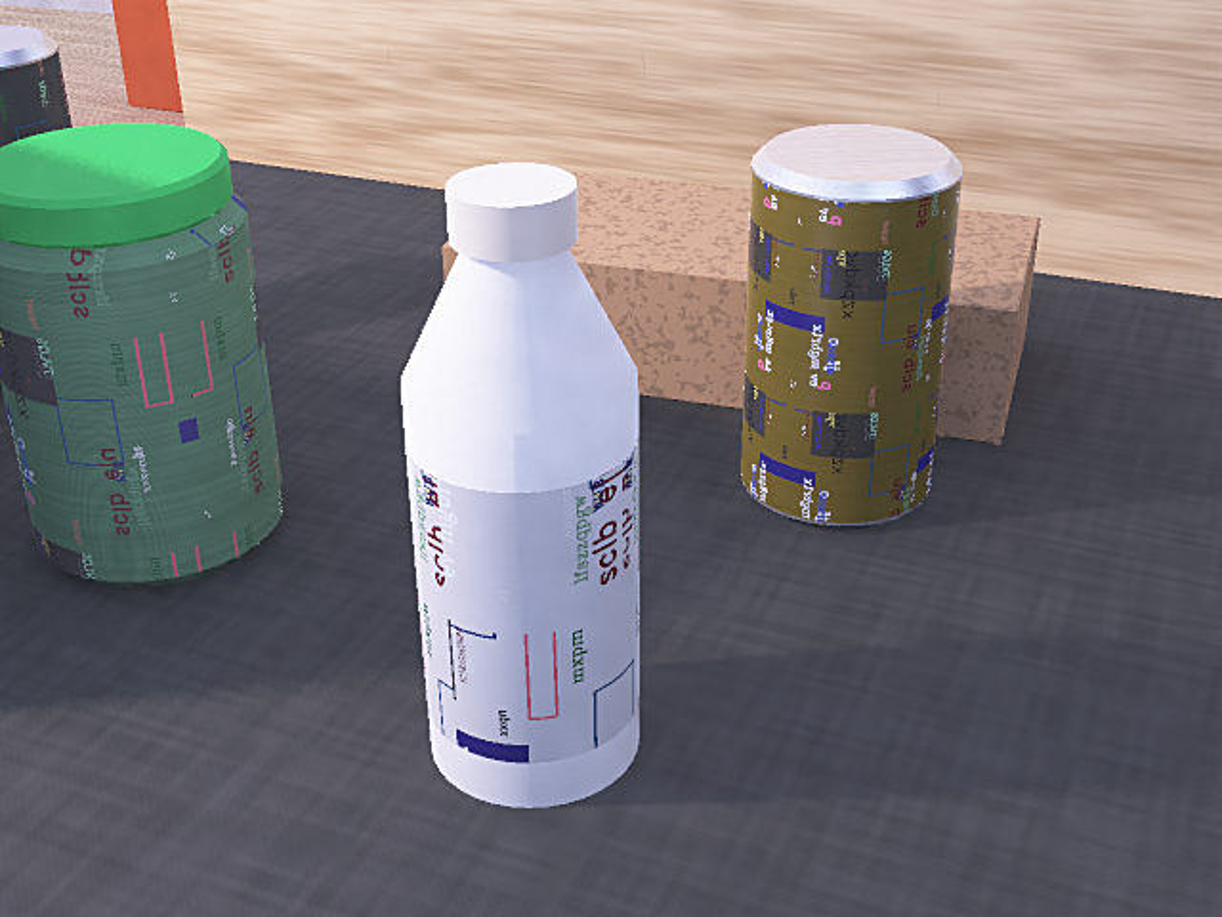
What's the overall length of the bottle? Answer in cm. 16.5 centimeters
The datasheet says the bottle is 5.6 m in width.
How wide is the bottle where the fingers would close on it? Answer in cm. About 5.6 centimeters, going by the photo. Is 5.6 m a typo?
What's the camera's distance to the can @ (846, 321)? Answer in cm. 48.8 centimeters
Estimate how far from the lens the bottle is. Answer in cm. 36.6 centimeters
